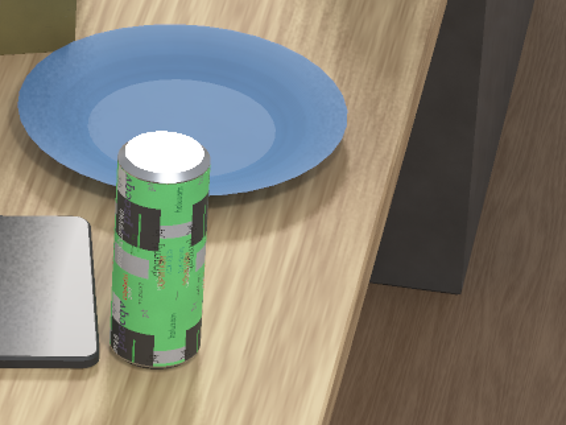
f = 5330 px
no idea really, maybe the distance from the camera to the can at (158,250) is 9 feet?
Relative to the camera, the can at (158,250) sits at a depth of 9.9 feet.
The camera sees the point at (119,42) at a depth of 11 feet.
